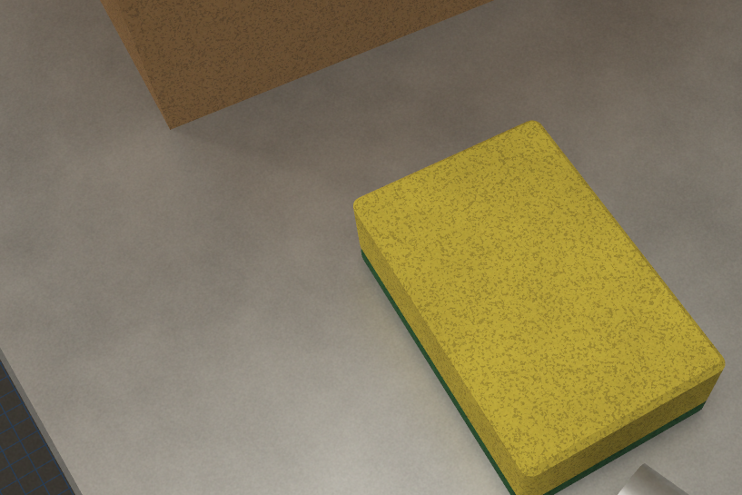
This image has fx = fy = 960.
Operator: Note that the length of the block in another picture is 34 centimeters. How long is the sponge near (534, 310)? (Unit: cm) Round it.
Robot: 11 centimeters
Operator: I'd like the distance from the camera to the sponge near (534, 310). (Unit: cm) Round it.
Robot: 29 centimeters
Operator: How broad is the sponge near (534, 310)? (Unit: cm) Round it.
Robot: 7 centimeters
